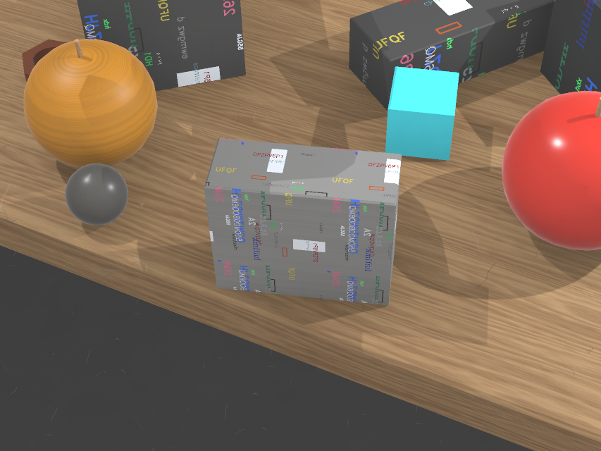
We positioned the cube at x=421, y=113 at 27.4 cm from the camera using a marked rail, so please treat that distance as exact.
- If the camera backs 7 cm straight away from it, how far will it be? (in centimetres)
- Going by the figure you gave, it's 34.4 cm.
